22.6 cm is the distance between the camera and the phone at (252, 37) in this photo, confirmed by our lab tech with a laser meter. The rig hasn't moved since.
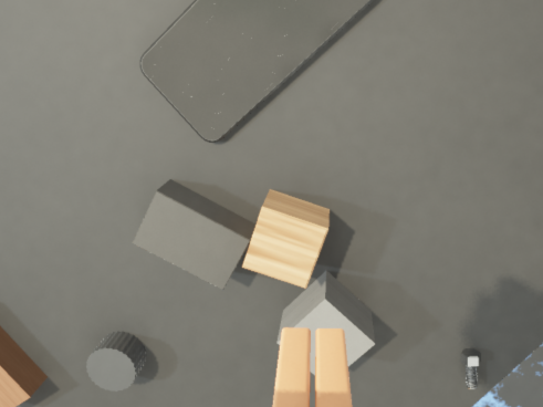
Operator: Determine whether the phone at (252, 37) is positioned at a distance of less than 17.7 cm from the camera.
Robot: no
